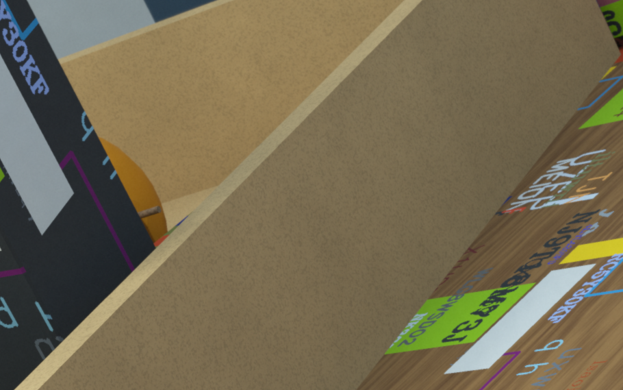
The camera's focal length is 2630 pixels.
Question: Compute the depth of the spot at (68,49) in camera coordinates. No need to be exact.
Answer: Approx. 157 cm

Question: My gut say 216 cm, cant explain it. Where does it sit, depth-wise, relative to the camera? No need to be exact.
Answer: Approx. 157 cm

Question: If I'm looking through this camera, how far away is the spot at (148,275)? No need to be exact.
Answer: Approx. 73 cm

